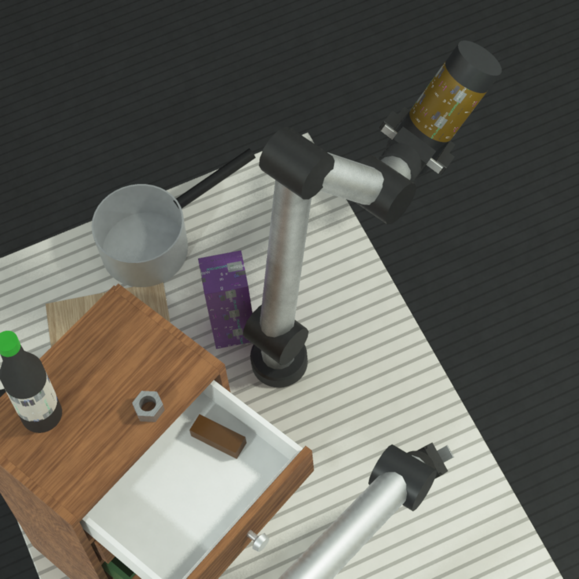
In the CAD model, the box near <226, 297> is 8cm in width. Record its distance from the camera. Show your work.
Actual size ≈ 8.0 cm (as stated)
Opposite edges: (206, 303), (250, 295)
Size in pixels = √((250 - 206)² + (303 - 295)²) = 45 px
Focal length ≈ 1490 px
Distance = focal length × actual size / size in pixels = 1490 × 8.0 / 45 = 264.9 cm
